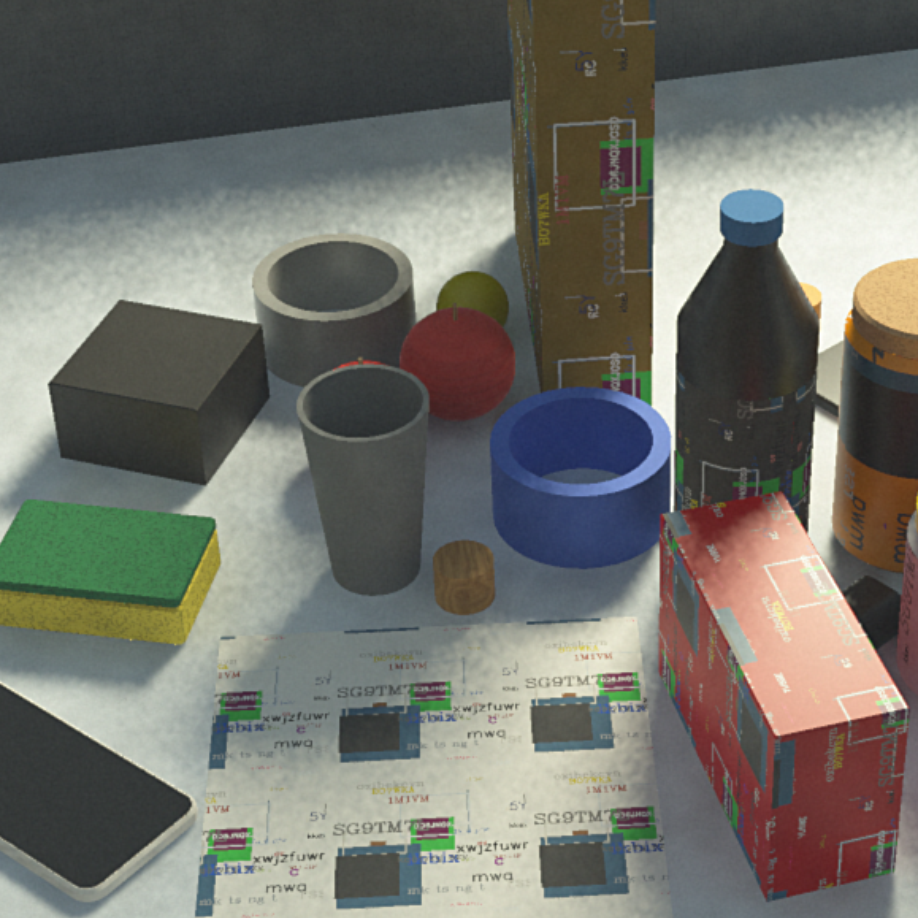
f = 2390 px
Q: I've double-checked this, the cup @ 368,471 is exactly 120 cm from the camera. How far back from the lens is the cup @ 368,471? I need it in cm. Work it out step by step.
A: Distance from the camera ≈ 120.0 cm (given)
No estimate is needed, so the answer is 120.0 cm.
